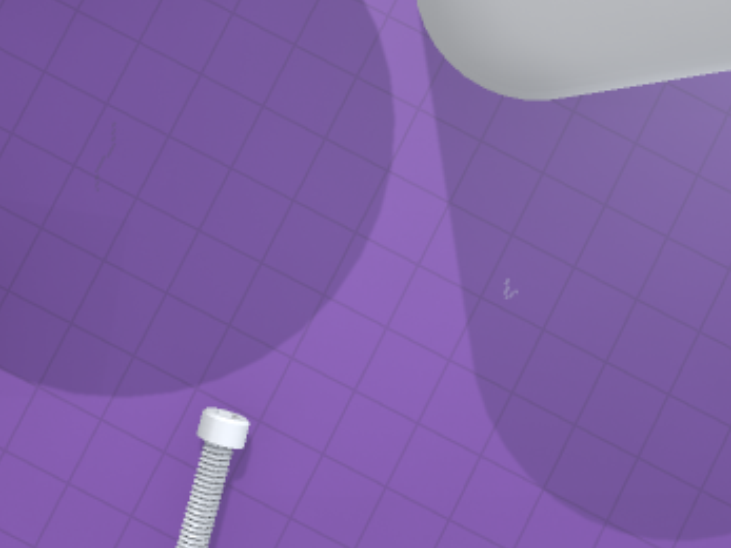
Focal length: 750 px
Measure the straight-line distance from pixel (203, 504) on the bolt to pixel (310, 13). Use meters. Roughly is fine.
0.1 m
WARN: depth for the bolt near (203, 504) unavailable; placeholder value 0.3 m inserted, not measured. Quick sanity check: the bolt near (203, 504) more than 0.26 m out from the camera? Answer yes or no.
no
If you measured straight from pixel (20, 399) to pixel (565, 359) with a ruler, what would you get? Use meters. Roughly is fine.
0.11 m
